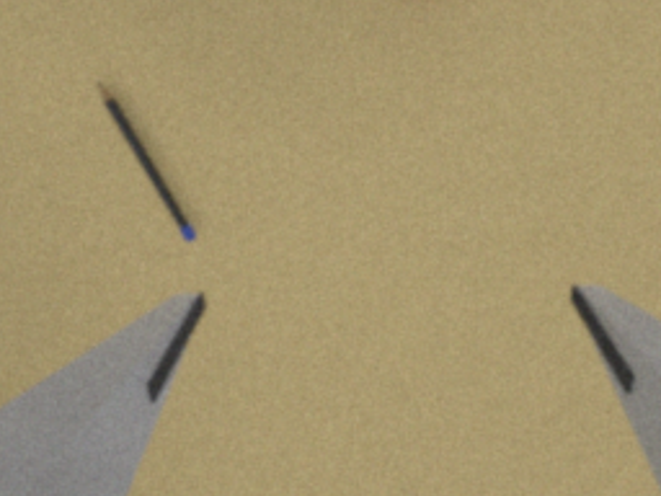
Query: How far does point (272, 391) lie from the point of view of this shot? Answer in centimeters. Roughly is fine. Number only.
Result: 45
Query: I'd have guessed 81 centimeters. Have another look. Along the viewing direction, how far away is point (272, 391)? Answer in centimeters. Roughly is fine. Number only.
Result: 45
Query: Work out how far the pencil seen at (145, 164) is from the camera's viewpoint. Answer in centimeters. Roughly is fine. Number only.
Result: 35
